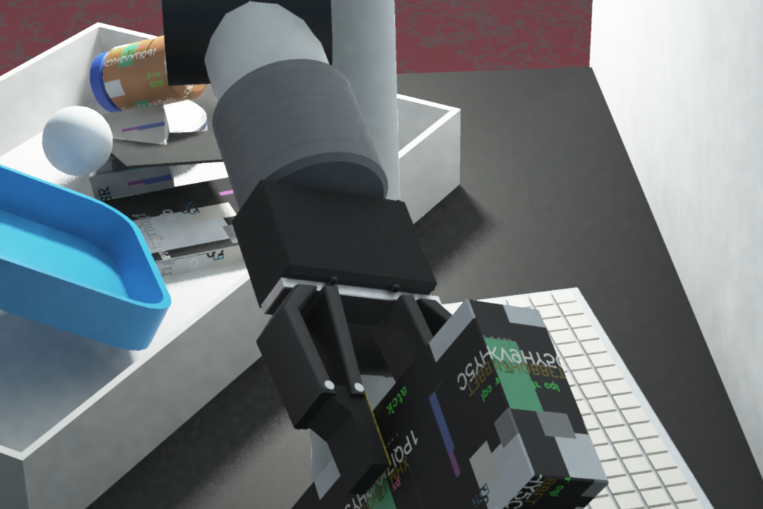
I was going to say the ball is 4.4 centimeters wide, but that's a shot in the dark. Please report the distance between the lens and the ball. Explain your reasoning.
Real size ≈ 5.8 cm
Endpoints: (52, 116), (102, 166)
Size in the image = √((102 - 52)² + (166 - 116)²) = 71 px
Focal length ≈ 1870 px
Depth = focal length × real size / size in the image = 1870 × 5.8 / 71 = 152.8 cm
